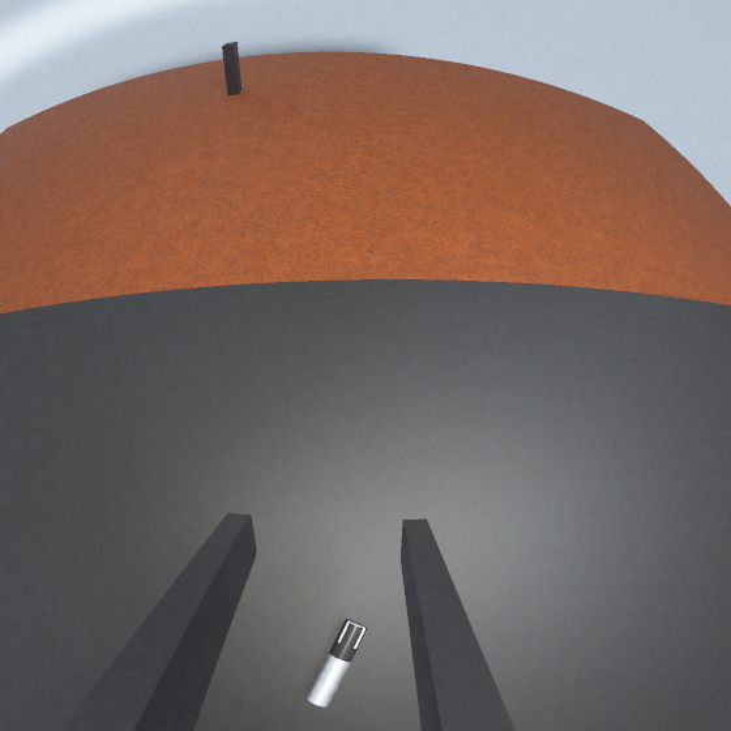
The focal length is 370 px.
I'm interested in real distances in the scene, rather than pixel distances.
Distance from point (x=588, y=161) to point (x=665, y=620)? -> Roughly 2.857 metres.
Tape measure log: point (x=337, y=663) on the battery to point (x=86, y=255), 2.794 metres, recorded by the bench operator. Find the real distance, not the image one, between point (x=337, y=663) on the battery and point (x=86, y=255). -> Using the given value, 2.794 metres.
